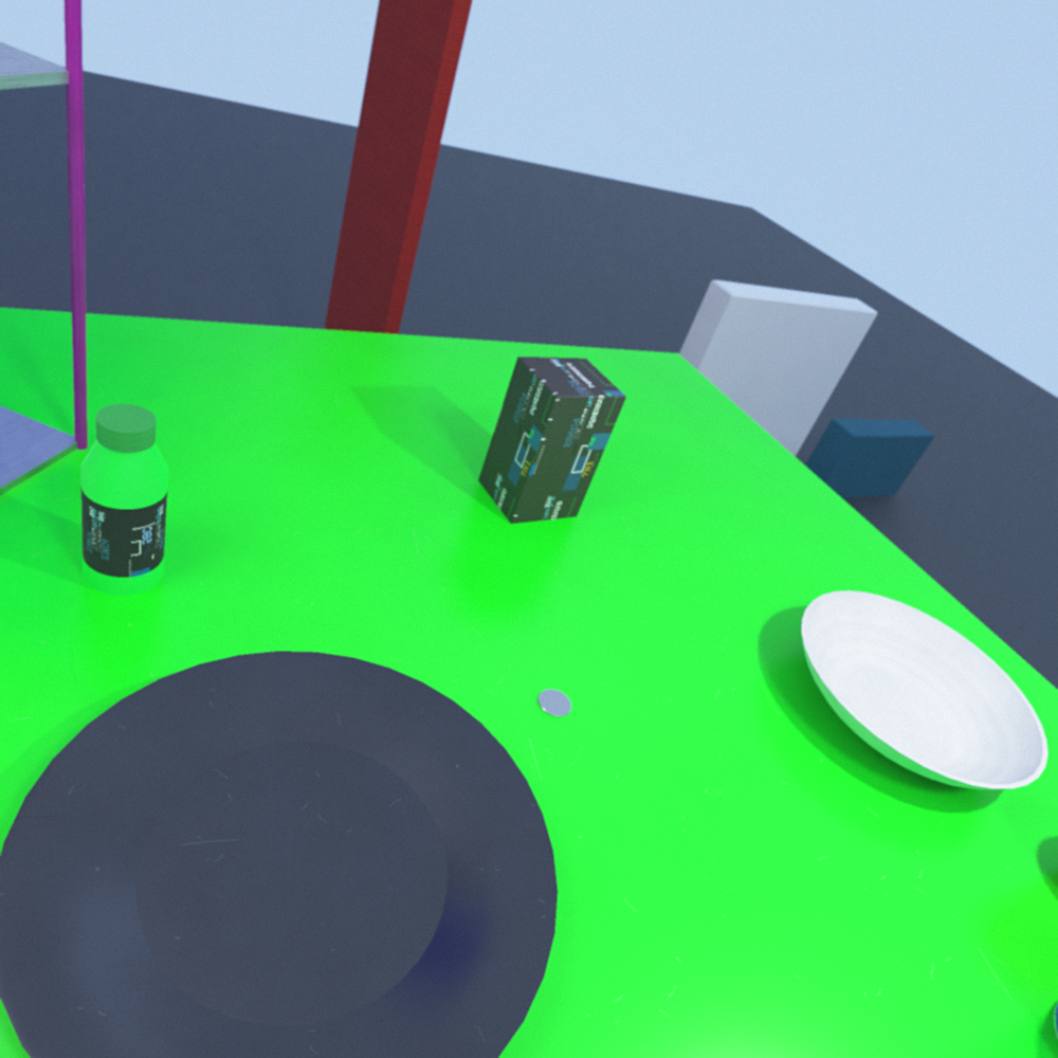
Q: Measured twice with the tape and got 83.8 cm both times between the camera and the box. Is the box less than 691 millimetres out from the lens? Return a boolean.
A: False
